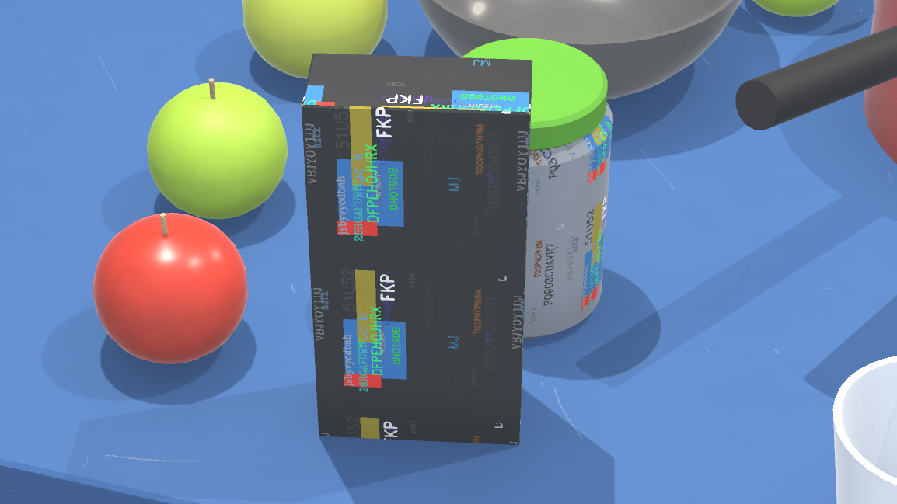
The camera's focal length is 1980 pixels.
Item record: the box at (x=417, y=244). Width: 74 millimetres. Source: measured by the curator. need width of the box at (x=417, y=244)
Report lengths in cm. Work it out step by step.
Physical size ≈ 7.4 cm, as given
Answer: 7.4 cm
